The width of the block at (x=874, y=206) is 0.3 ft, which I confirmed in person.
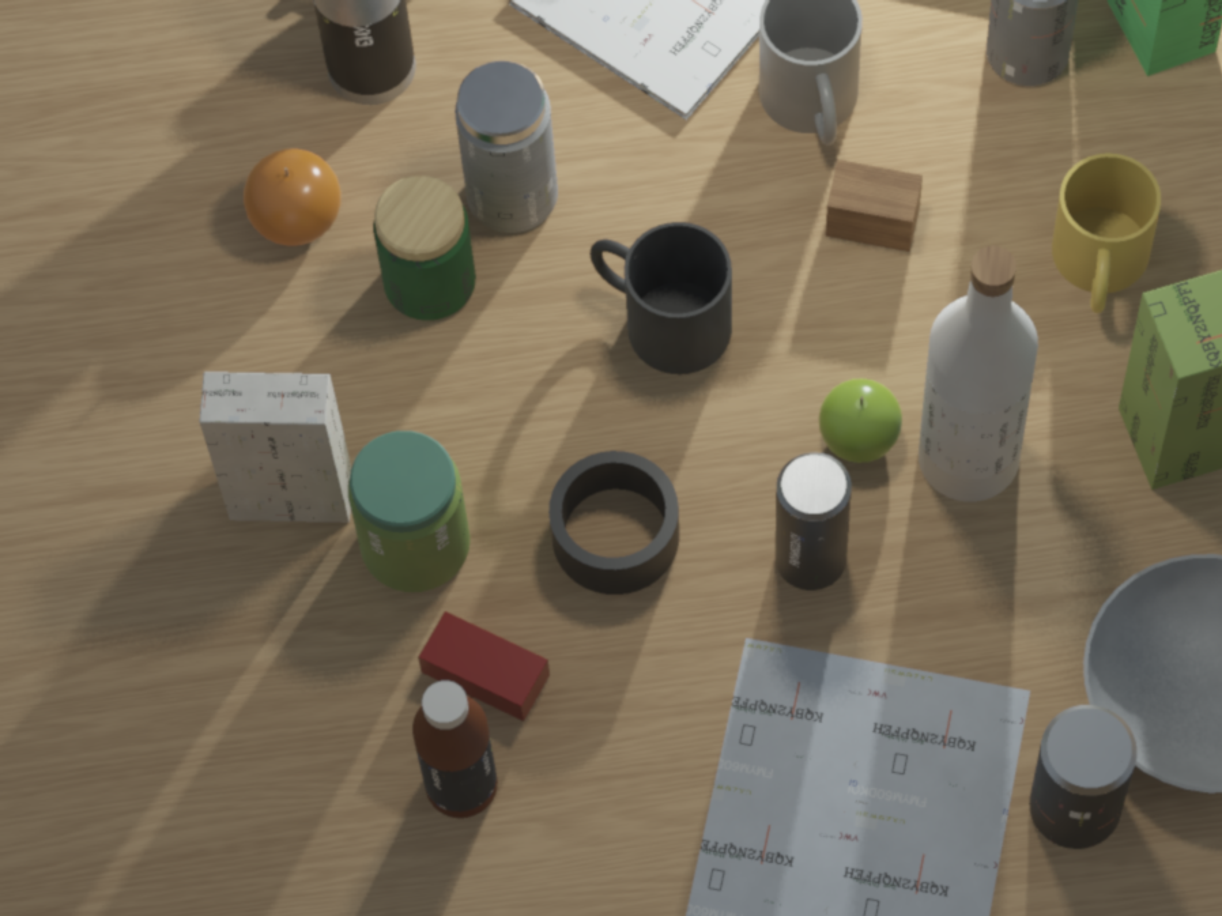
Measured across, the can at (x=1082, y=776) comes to 0.3 ft.
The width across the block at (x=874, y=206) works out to 0.3 ft.
